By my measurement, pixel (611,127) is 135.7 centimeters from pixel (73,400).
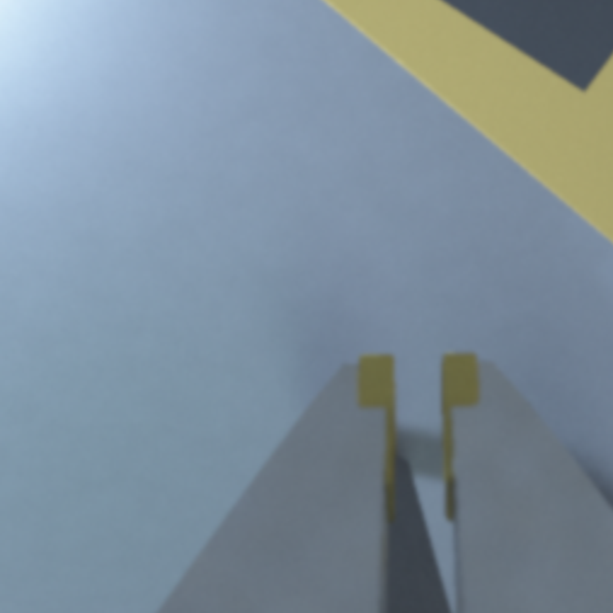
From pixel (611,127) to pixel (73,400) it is 135.7 centimeters.
